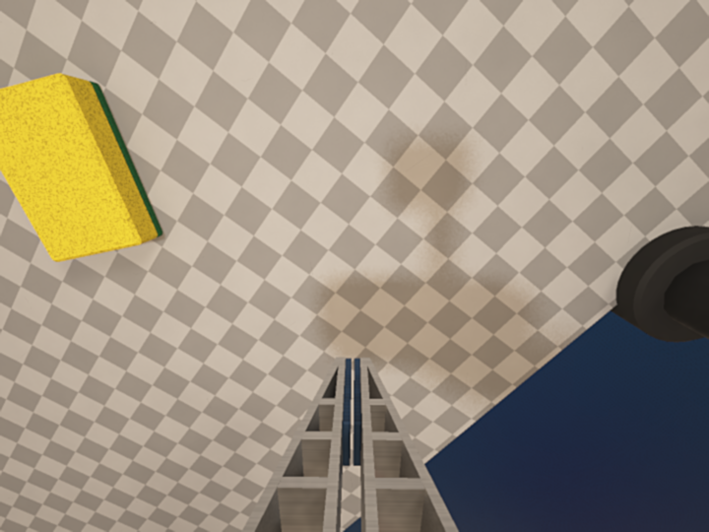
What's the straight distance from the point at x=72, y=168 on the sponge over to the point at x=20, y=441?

About 31.6 cm

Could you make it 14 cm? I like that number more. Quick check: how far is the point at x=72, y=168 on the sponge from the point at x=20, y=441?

About 31.6 cm

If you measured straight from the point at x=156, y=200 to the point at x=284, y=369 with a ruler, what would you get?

About 17.3 cm

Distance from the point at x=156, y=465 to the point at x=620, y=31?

About 53.1 cm

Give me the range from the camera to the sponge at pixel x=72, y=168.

About 19.5 cm

